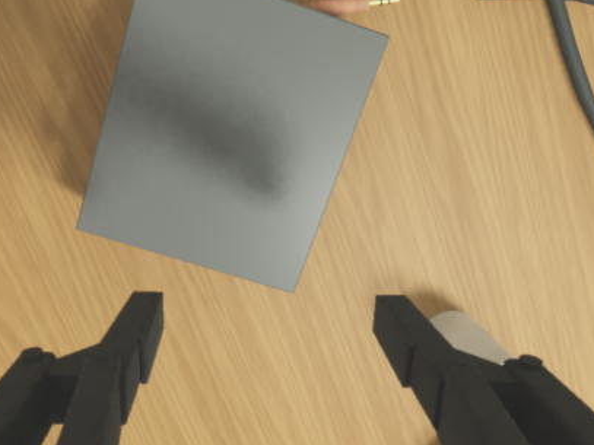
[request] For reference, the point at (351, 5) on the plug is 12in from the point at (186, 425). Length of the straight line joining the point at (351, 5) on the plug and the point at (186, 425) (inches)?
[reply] 12
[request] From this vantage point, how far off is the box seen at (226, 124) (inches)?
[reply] 10.6
